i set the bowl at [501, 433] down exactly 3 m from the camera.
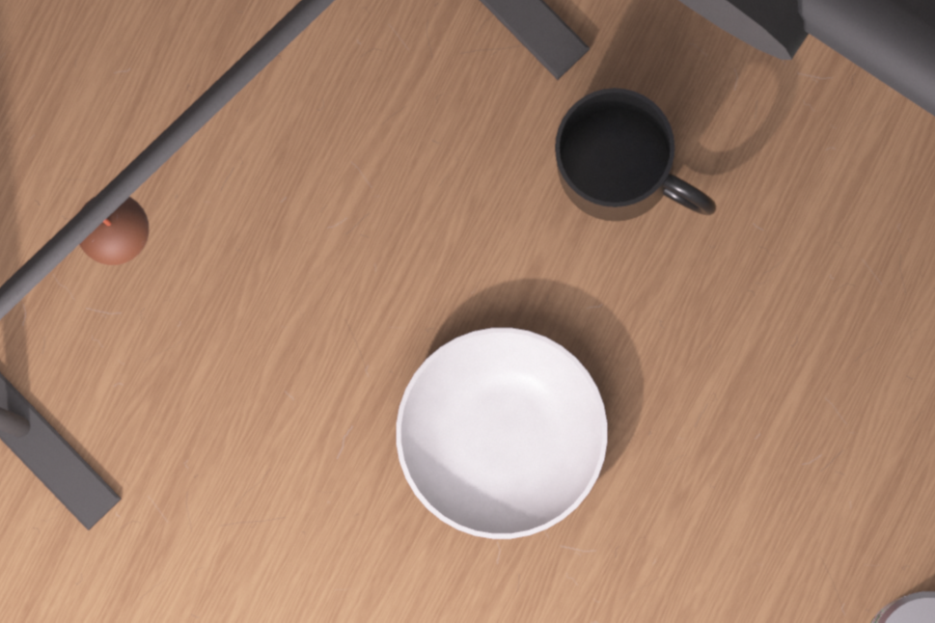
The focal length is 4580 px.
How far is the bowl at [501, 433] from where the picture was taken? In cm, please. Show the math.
Distance ≈ 300.0 cm (from the question)
There's nothing to calculate: the depth is 300.0 cm.
